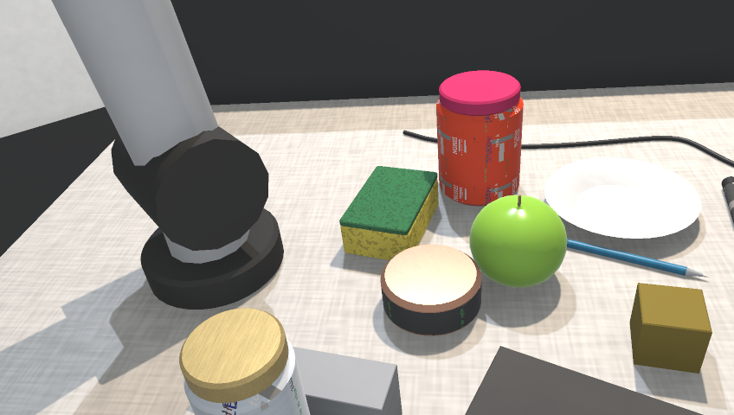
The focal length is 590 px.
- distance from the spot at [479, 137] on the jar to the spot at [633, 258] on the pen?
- approximately 17.8 centimetres
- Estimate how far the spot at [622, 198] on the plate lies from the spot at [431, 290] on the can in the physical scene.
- approximately 25.8 centimetres
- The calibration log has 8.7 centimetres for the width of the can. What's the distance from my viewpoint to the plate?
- approximately 66 centimetres
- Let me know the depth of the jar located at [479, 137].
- approximately 62.5 centimetres
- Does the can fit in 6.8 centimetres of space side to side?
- no
